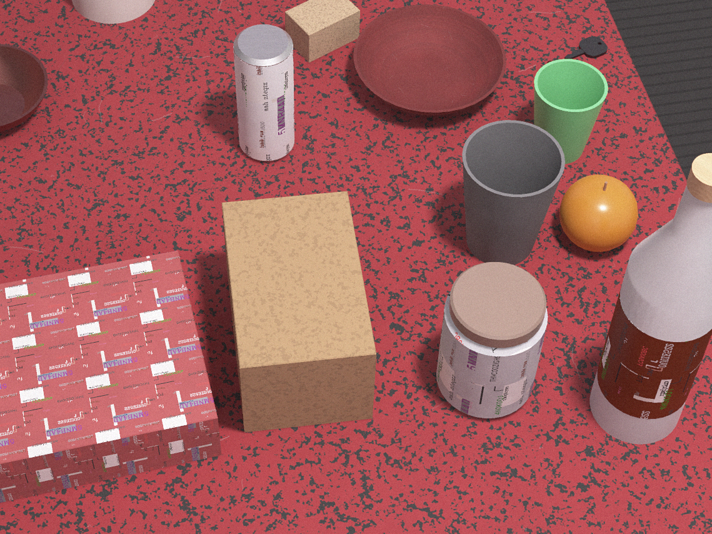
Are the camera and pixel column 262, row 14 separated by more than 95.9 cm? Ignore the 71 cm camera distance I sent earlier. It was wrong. Yes.
